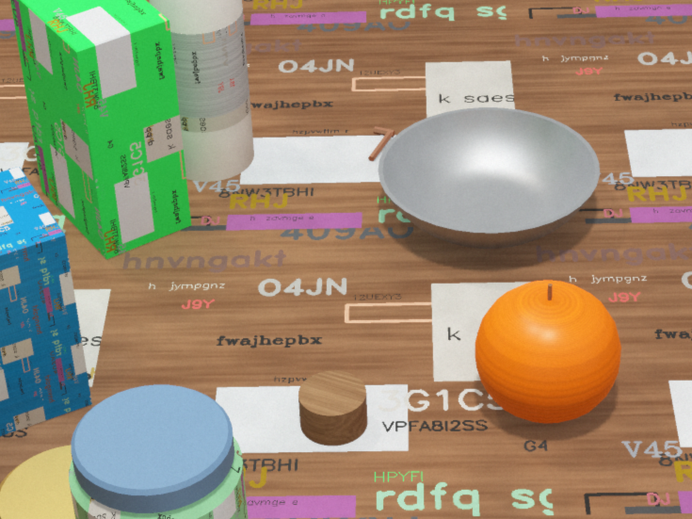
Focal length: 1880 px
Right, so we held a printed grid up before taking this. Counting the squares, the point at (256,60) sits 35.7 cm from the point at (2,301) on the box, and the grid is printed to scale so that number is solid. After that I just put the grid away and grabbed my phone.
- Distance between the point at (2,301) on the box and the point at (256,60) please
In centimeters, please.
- 35.7 cm
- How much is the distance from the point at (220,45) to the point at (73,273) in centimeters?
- ~14.6 cm
